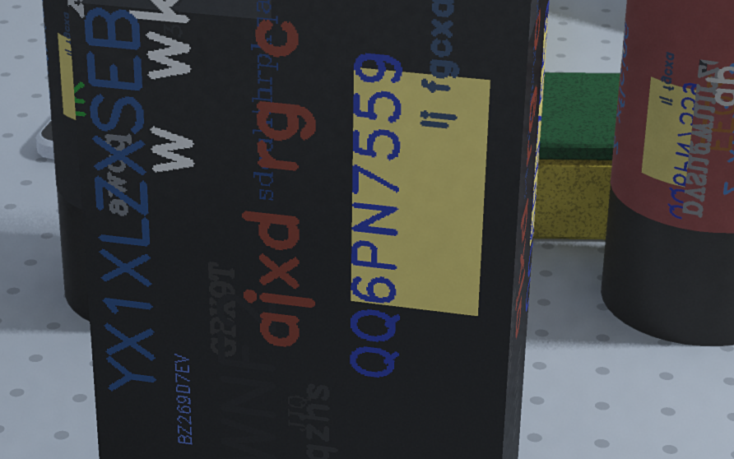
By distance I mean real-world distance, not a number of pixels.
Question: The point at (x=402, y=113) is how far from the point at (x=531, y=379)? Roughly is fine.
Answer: 20 centimetres

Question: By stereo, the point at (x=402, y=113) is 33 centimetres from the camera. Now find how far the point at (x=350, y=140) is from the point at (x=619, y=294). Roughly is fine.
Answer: 23 centimetres

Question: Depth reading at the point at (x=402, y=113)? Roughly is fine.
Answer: 33 centimetres

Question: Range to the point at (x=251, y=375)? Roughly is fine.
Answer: 37 centimetres

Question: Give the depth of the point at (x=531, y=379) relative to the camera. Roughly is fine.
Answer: 52 centimetres

